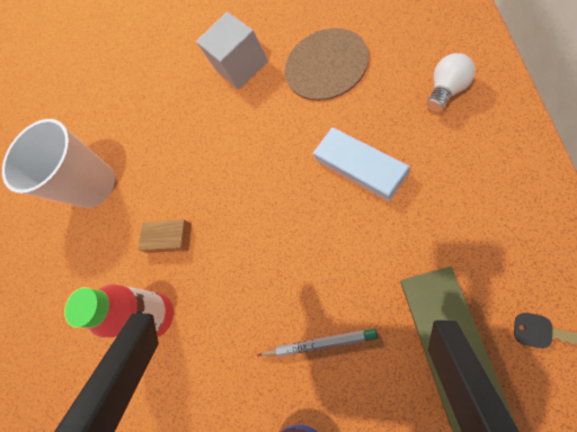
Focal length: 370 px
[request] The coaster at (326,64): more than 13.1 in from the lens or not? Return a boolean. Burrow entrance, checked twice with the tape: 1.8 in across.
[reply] true
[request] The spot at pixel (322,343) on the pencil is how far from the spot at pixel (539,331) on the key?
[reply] approx. 6.4 in
